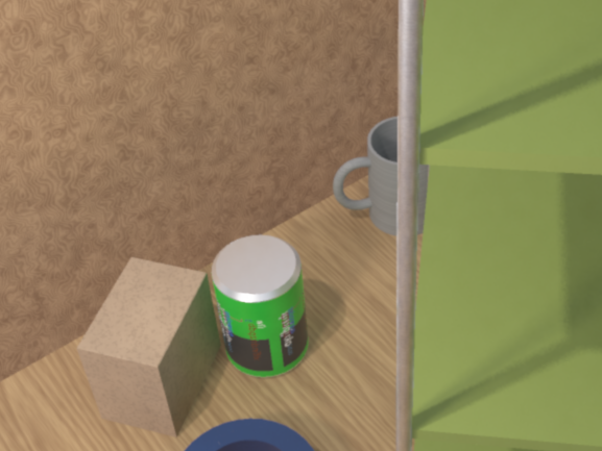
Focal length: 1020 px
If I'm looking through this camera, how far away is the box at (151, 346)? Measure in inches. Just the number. 31.4
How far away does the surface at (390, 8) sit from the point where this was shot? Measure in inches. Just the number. 47.1
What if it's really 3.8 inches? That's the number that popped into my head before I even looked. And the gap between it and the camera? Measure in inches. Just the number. 47.1
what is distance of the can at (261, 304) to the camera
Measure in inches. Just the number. 32.2
